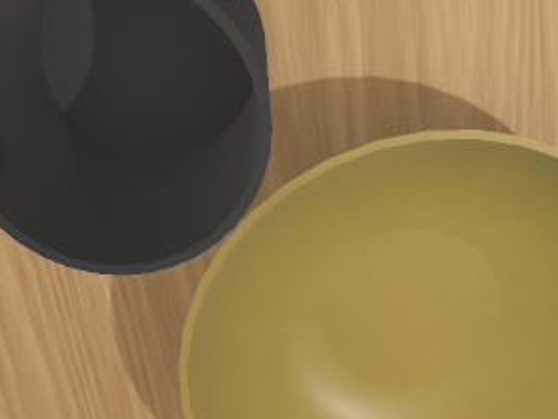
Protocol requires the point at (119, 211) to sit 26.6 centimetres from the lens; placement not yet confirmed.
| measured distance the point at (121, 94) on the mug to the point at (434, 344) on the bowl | 16.5 centimetres. |
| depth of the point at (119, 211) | 27.5 centimetres. |
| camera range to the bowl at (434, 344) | 36.1 centimetres. |
